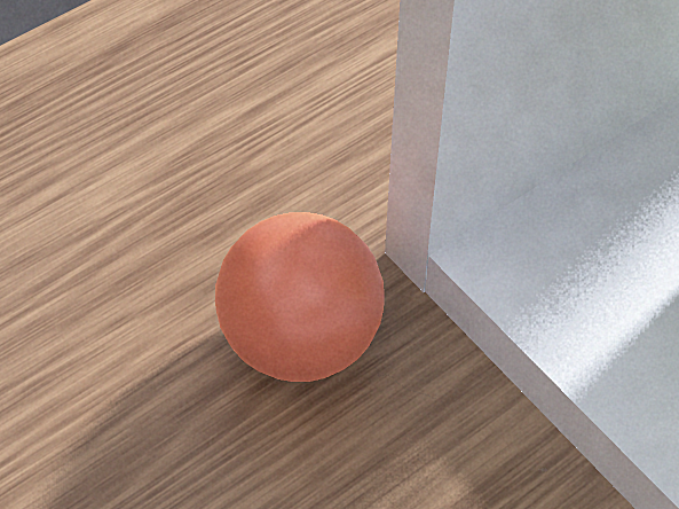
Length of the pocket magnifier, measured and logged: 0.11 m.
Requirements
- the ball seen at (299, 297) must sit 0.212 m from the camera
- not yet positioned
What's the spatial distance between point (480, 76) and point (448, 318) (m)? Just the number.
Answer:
0.075
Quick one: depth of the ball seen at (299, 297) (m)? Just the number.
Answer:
0.291
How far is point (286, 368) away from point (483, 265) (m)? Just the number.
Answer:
0.057
